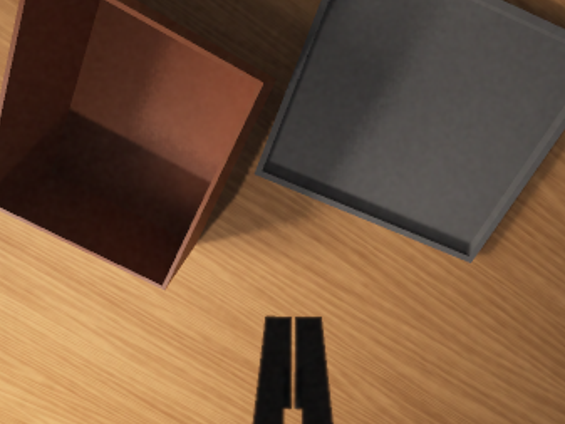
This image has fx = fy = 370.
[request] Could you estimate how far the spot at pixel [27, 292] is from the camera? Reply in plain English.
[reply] The distance from the camera to the spot at pixel [27, 292] is 42.8 centimetres.
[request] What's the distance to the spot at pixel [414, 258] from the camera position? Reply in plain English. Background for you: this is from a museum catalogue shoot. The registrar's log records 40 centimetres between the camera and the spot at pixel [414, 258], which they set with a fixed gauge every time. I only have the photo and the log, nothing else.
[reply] The camera sees the spot at pixel [414, 258] at a depth of 40 centimetres.
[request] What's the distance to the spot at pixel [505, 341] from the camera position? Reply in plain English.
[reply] The camera sees the spot at pixel [505, 341] at a depth of 42.8 centimetres.
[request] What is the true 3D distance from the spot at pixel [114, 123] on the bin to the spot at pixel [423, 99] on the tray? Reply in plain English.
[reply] The distance from the spot at pixel [114, 123] on the bin to the spot at pixel [423, 99] on the tray is 29.9 centimetres.
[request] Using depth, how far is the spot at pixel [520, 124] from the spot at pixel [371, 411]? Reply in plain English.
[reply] Going straight from the spot at pixel [520, 124] to the spot at pixel [371, 411] covers 38.6 centimetres.
